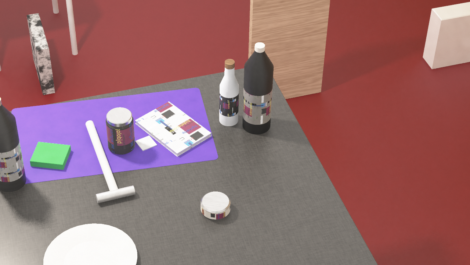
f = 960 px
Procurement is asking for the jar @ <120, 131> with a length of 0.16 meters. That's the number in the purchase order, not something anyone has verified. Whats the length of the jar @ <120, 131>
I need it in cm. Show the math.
Distance ≈ 287.2 cm
Endpoints: (118, 107), (121, 154)
Size in pixels = √((121 - 118)² + (154 - 107)²) = 47 px
Actual size = distance × size in pixels / focal length = 287.2 × 47 / 960 = 14.1 cm
